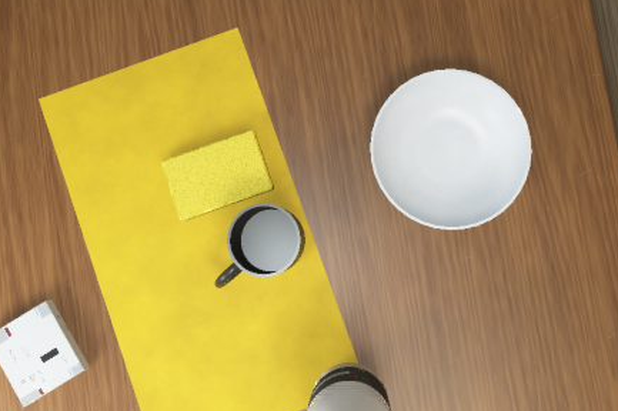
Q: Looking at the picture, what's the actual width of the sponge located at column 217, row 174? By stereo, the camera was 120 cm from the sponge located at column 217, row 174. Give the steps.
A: Depth = 120.0 cm, as given
Endpoints: (207, 146), (227, 204)
Apparent size = √((227 − 207)² + (204 − 146)²) = 61 px
Focal length ≈ 1030 px
Real size = depth × apparent size / focal length = 120.0 × 61 / 1030 = 7.1 cm
